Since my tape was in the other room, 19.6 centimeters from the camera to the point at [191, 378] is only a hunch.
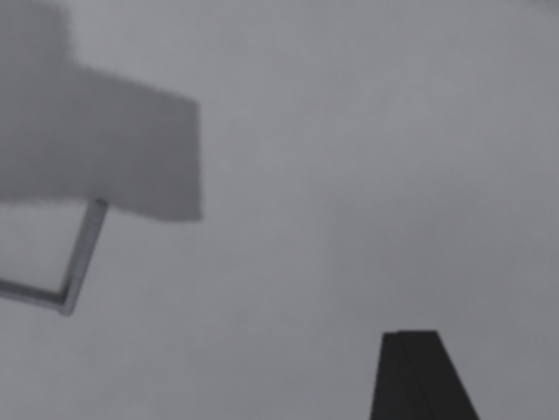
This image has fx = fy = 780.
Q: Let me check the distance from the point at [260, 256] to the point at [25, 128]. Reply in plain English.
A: It's about 5.3 centimeters.
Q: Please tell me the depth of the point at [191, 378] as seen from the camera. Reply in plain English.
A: It's 16.8 centimeters away.
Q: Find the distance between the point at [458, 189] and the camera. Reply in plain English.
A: The camera is 16 centimeters from the point at [458, 189].
